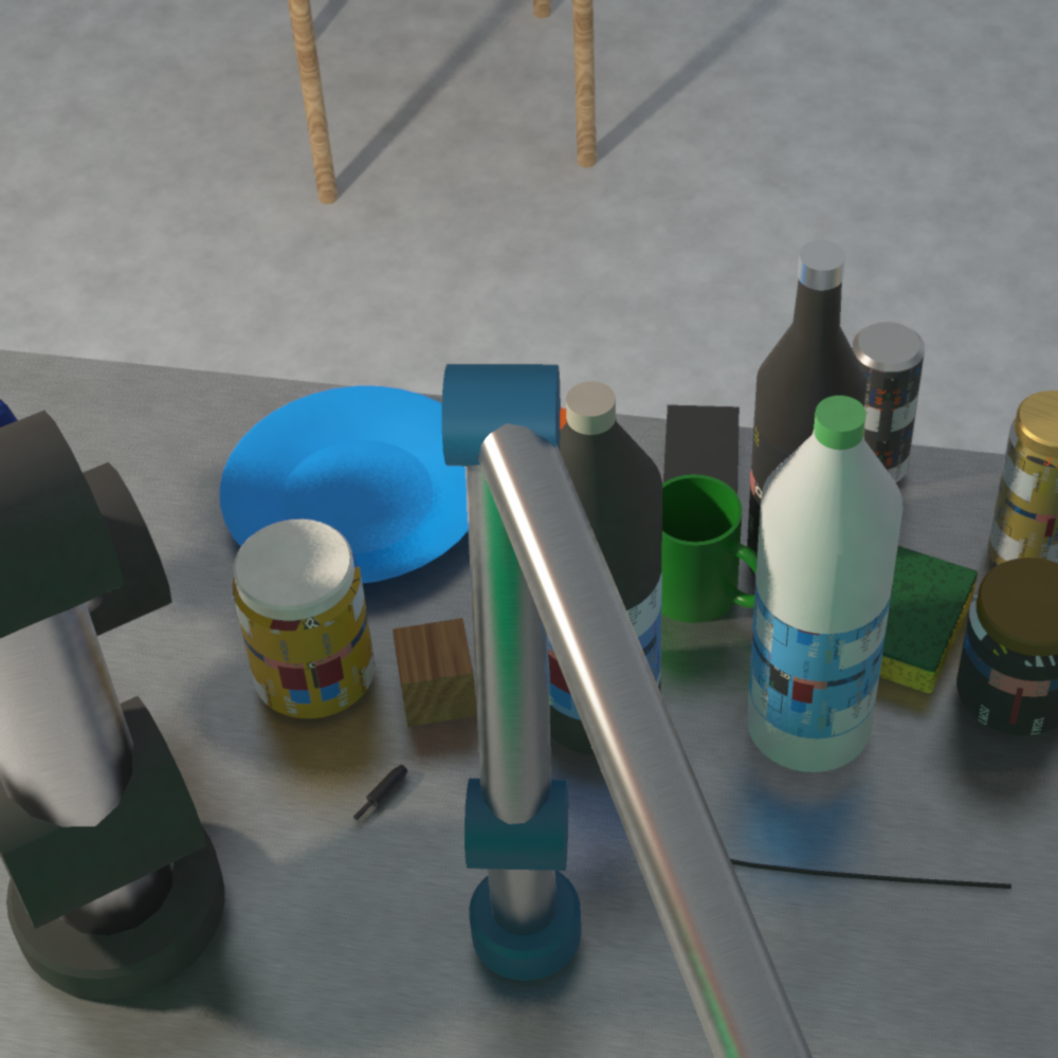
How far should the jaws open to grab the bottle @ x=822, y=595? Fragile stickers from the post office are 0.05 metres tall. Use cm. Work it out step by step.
Distance: about 130.5 cm
Edge pixels: (755, 579), (890, 588)
Size in the image = sqrt((890 - 755)^2 + (588 - 579)^2) = 135 px
Focal length: about 2040 px
Real size = distance * size in the image / focal length = 130.5 * 135 / 2040 = 8.6 cm
